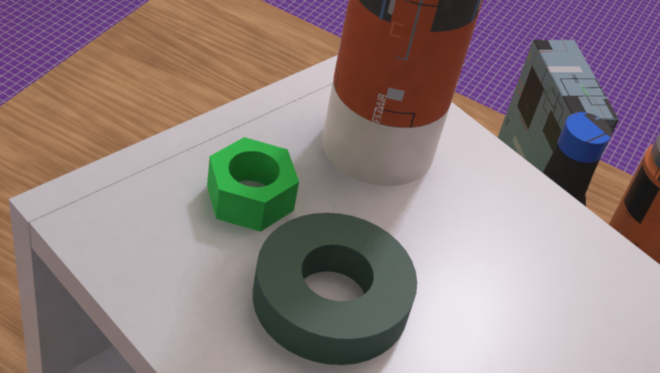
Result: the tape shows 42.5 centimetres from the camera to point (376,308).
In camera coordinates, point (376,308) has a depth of 42.5 centimetres.
